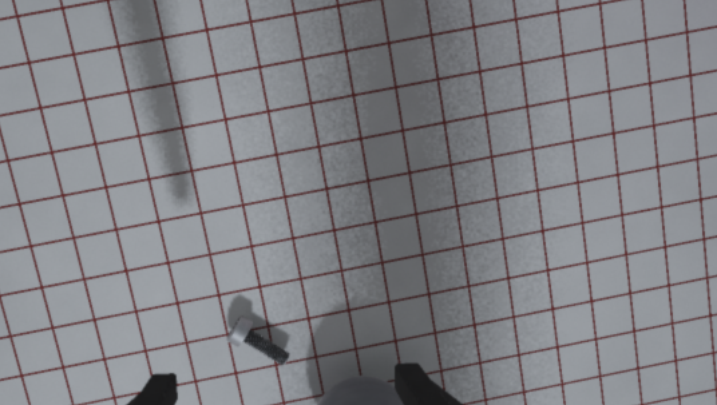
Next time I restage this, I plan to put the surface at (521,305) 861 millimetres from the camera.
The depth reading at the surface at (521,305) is 213 millimetres.
